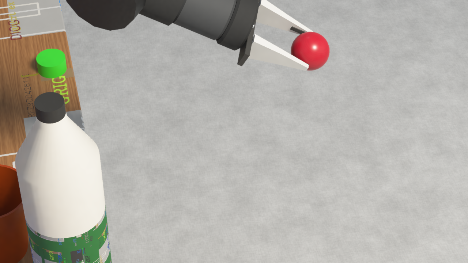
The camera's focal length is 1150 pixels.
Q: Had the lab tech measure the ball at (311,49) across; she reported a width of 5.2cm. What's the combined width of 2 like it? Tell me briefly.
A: That would be 10.4cm.
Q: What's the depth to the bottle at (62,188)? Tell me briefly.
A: The camera is 147.8cm from the bottle at (62,188).
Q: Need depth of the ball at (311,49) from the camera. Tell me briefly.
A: That's 156cm.
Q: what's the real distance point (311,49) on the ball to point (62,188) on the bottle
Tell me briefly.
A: 38.3cm
